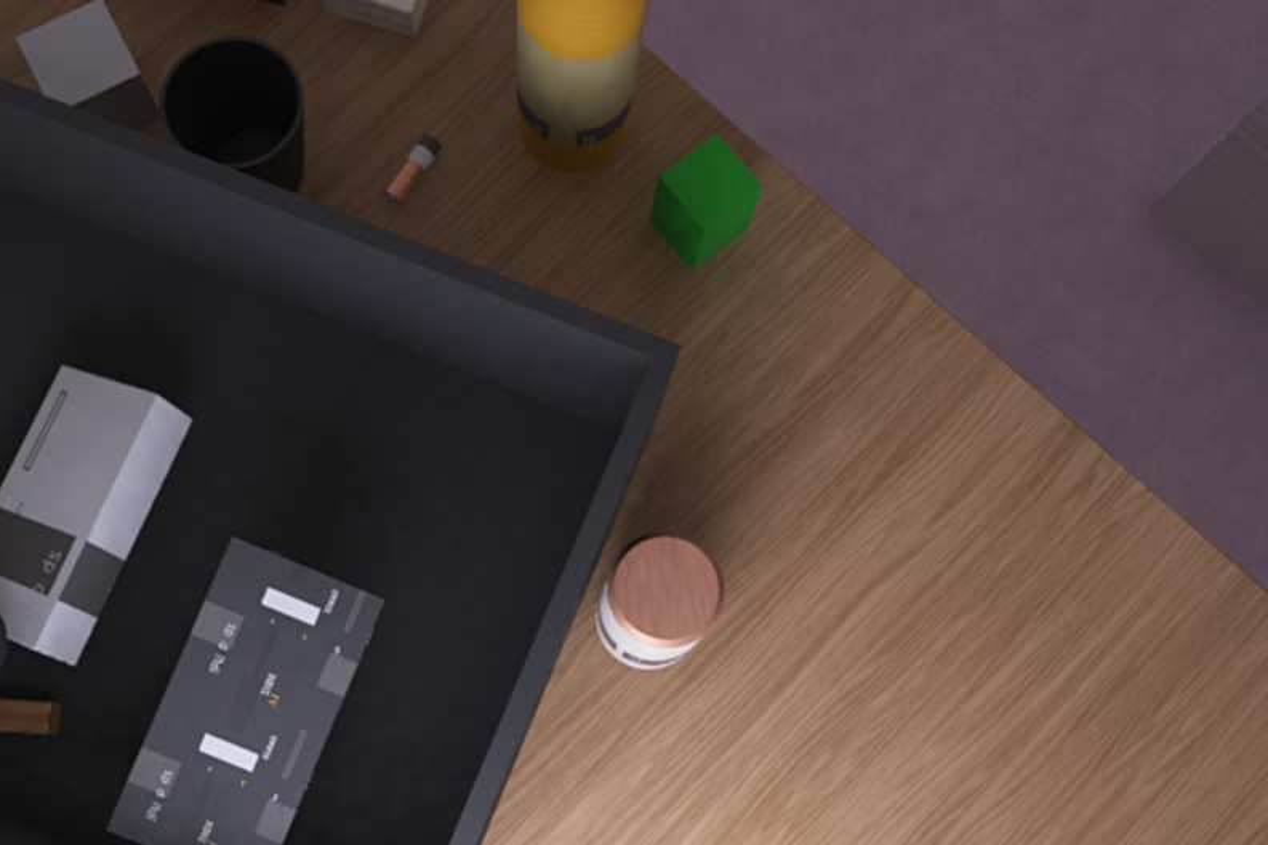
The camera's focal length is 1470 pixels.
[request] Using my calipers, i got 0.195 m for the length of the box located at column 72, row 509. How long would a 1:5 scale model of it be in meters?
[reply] 0.039 m
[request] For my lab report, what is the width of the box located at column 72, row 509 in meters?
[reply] 0.108 m
